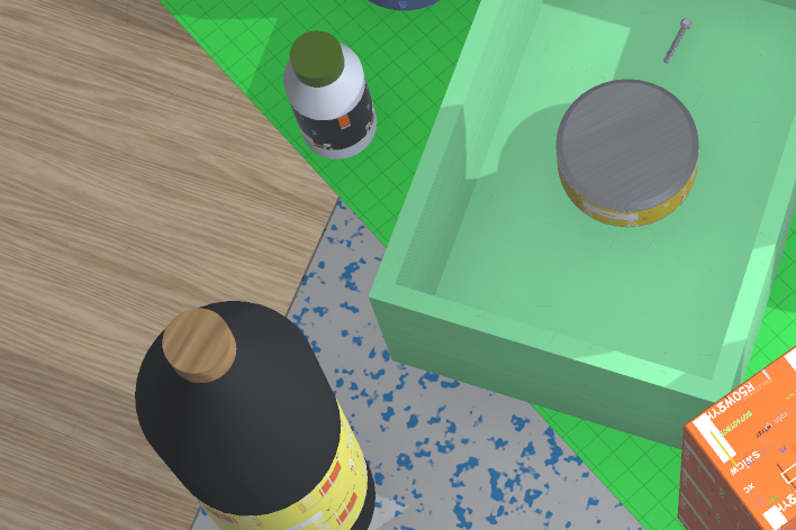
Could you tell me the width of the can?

8.3 centimetres

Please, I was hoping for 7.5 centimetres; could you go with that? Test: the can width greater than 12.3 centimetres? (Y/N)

N

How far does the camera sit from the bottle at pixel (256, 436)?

101 centimetres

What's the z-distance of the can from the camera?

129.1 centimetres

